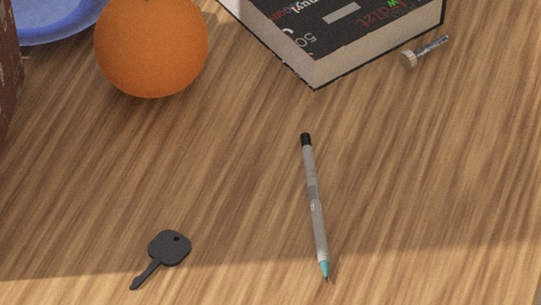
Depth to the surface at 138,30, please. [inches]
roughly 34.6 inches

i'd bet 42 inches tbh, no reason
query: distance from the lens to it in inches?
roughly 34.6 inches

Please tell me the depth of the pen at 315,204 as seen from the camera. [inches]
roughly 33.7 inches

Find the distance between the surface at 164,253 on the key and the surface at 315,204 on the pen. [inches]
roughly 4.2 inches

